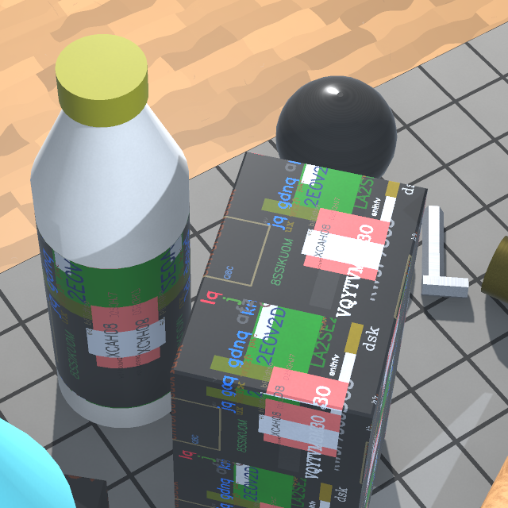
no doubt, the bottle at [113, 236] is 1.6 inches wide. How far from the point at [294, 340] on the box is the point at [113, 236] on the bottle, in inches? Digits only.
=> 2.8
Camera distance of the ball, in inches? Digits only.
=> 19.7
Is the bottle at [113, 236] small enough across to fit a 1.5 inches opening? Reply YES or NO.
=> NO
